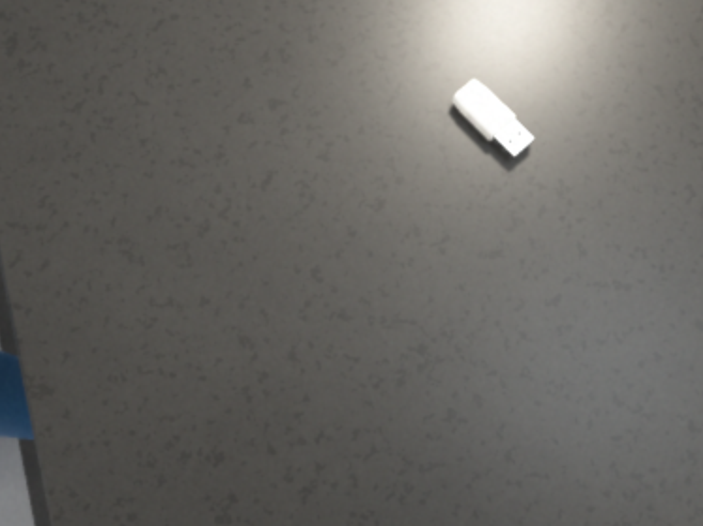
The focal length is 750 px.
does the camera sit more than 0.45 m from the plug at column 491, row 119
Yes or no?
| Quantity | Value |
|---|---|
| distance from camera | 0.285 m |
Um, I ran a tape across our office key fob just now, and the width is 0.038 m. No.
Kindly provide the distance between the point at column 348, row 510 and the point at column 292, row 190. 0.117 m.
